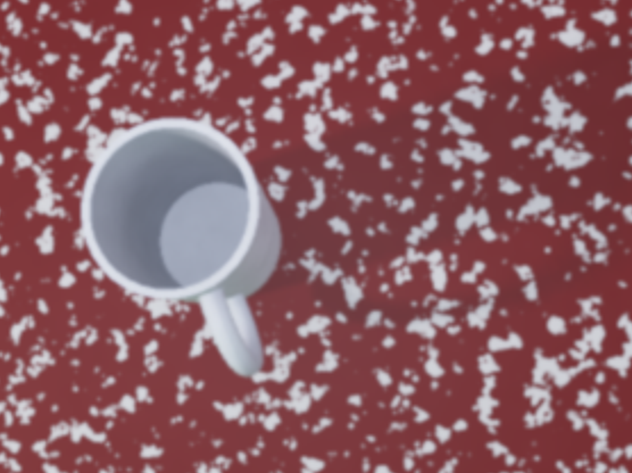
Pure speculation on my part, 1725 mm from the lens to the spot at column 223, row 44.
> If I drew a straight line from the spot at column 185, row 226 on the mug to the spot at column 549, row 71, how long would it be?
198 mm
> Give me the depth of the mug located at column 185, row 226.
357 mm
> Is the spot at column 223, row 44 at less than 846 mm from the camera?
yep
